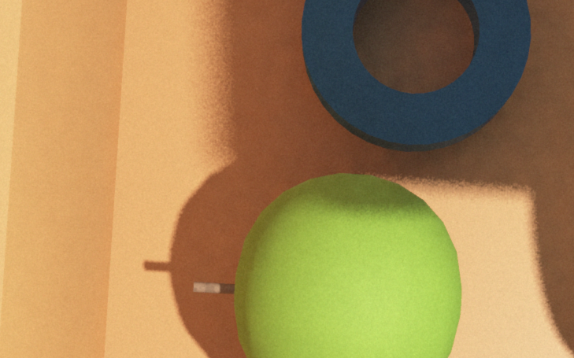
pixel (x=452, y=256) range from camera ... 47.7 cm
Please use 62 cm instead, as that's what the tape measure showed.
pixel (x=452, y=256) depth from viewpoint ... 62 cm
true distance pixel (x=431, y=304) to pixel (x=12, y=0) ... 19.5 cm
